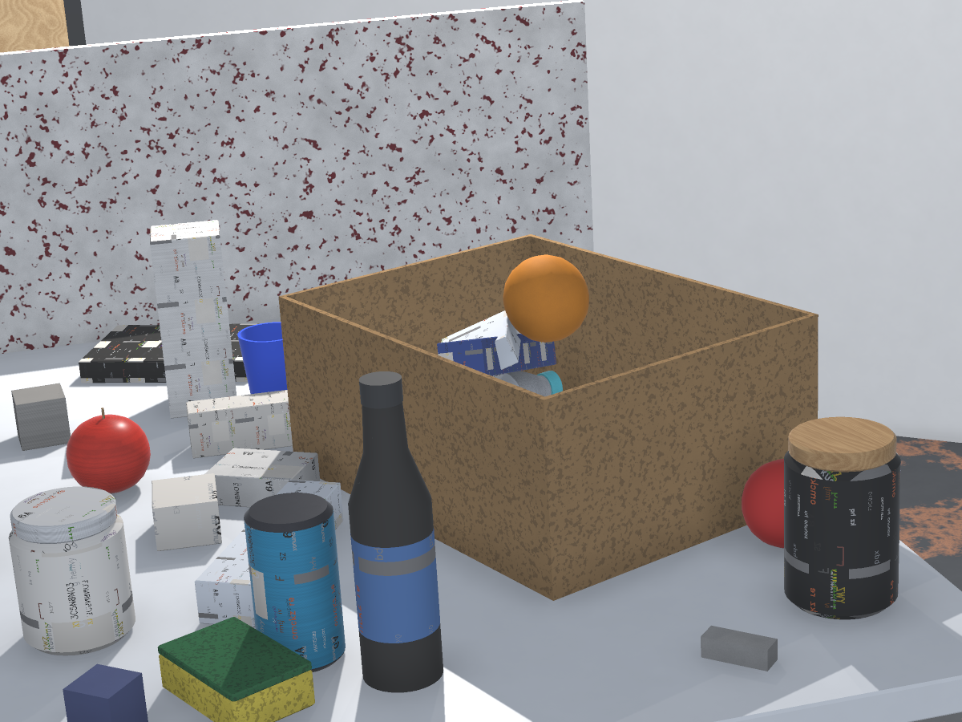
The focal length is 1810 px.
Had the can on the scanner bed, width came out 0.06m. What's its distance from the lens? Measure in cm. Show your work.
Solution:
Physical size = 6.0 cm (as stated)
Edge pixels: (251, 586), (339, 578)
Size in pixels = sqrt((339 - 251)^2 + (586 - 578)^2) = 88 px
Distance from the camera = focal length * physical size / size in pixels = 1810 * 6.0 / 88 = 123.4 cm
